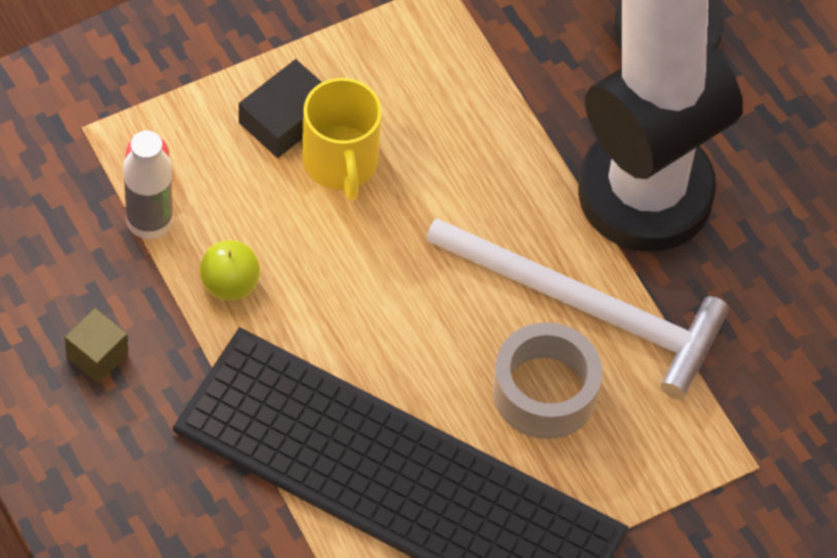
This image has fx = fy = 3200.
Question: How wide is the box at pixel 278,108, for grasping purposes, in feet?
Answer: About 0.3 feet.

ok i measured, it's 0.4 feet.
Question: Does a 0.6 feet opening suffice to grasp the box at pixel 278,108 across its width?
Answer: Yes.

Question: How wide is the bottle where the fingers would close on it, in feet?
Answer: About 0.2 feet.

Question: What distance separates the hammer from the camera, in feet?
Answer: About 14.2 feet.

